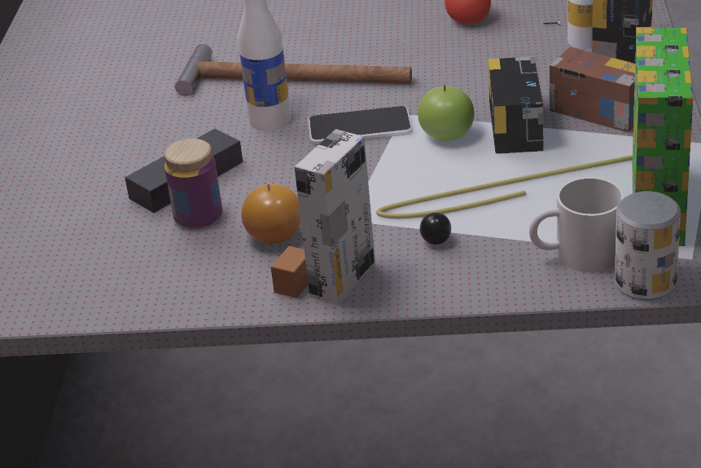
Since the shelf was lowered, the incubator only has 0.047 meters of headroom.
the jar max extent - 0.11 meters
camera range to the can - 1.64 meters
